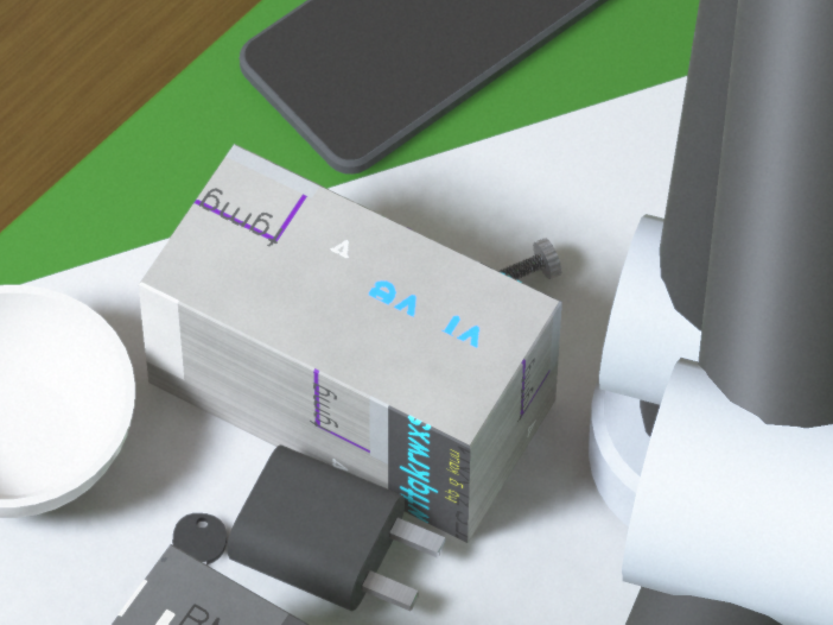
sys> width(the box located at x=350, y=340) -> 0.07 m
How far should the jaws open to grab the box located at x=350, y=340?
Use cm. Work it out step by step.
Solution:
True span ~ 7.0 cm (given)
There's nothing to calculate: the width is 7.0 cm.
